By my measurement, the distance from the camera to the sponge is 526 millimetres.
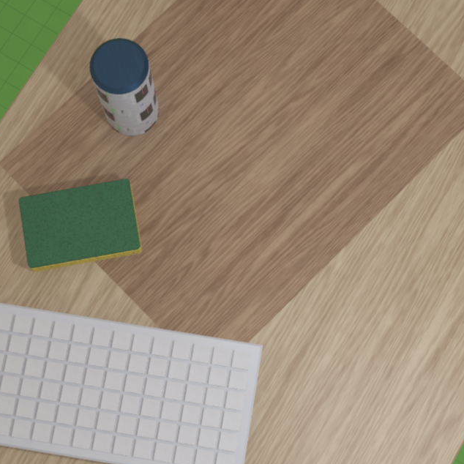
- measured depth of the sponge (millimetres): 526
